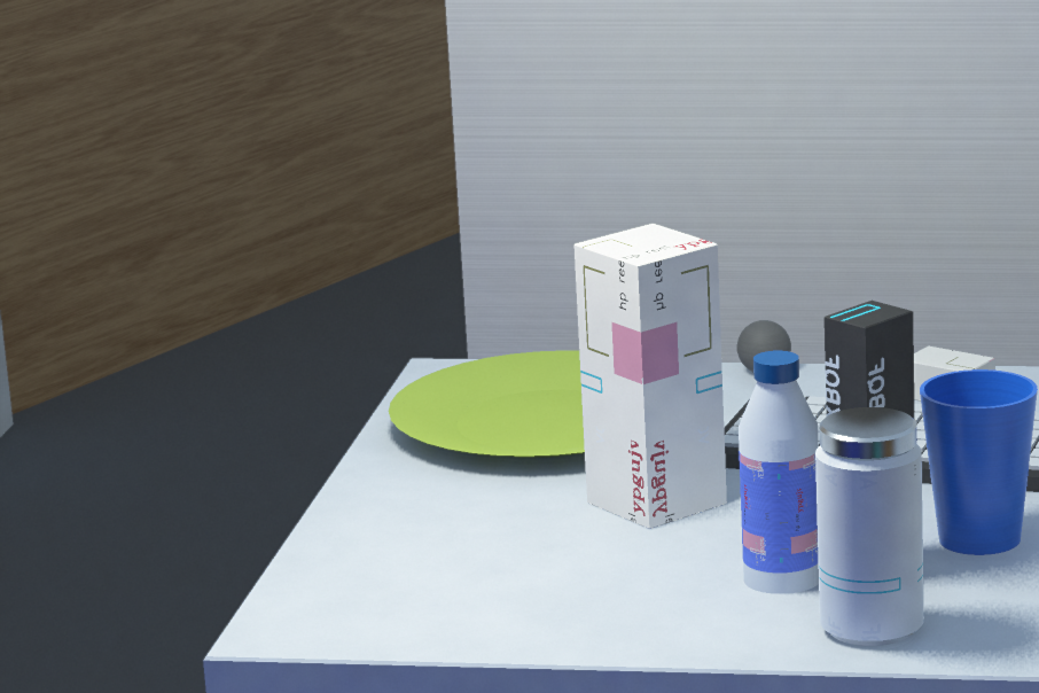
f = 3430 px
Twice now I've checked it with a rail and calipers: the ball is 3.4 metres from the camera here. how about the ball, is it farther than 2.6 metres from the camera Yes
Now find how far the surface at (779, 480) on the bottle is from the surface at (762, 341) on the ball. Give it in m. 0.6 metres
